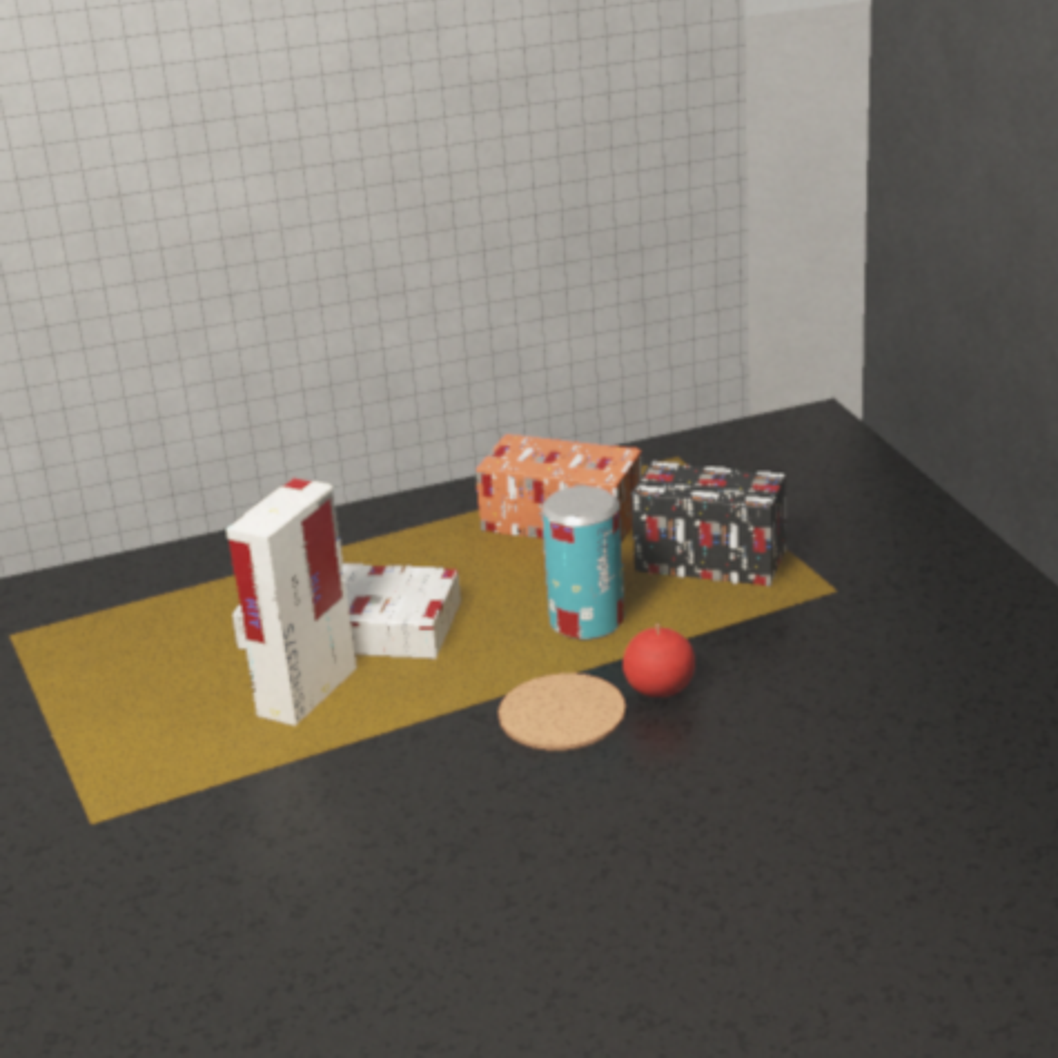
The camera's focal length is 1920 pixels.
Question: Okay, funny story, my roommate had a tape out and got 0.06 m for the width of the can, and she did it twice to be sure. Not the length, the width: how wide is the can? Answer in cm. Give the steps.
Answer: Actual span = 6.0 cm (your figure)
There's nothing to calculate: the width is 6.0 cm.
